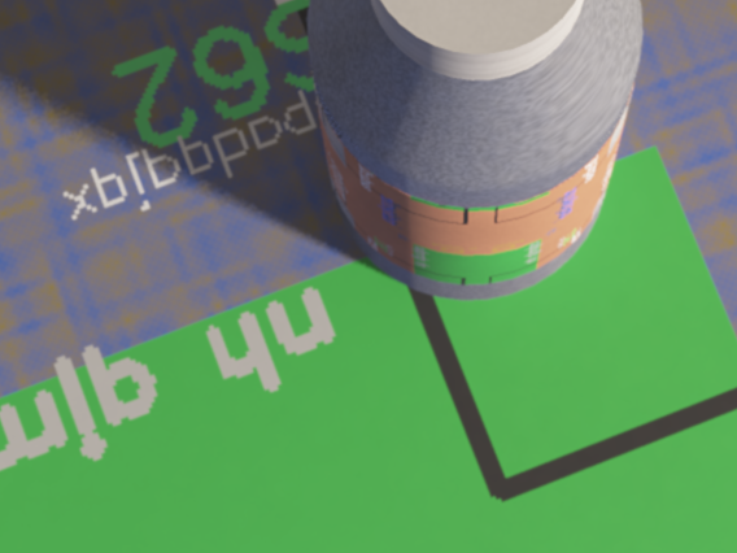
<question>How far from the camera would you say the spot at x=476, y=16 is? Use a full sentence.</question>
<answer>The camera is separated from the spot at x=476, y=16 by 14.2 in.</answer>
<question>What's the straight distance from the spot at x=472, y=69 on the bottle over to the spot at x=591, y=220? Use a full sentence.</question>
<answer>The straight-line distance between the spot at x=472, y=69 on the bottle and the spot at x=591, y=220 is 4.1 in.</answer>
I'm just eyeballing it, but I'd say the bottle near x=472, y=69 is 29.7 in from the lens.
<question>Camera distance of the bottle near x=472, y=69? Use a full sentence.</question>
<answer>The bottle near x=472, y=69 has a depth from the camera of 14.5 in.</answer>
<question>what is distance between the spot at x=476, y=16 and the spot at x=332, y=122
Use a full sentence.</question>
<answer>The distance from the spot at x=476, y=16 to the spot at x=332, y=122 is 2 in.</answer>
